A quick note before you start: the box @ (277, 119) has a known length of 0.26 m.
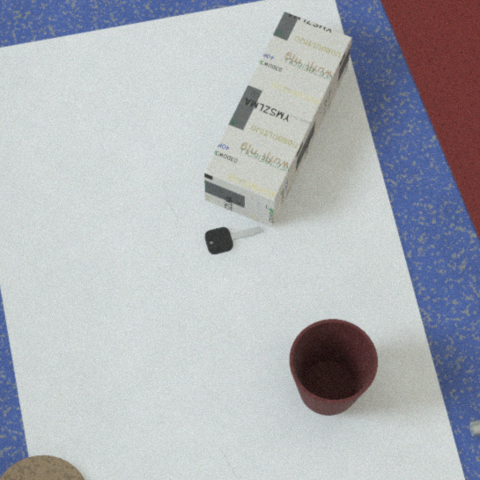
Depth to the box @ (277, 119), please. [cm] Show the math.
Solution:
Physical size = 26.0 cm (from the question)
Edges: (233, 210), (320, 25)
Size in pixels = √((320 - 233)² + (210 - 25)²) = 204 px
Focal length ≈ 1570 px
Depth = focal length · physical size / size in pixels = 1570 · 26.0 / 204 = 200.1 cm
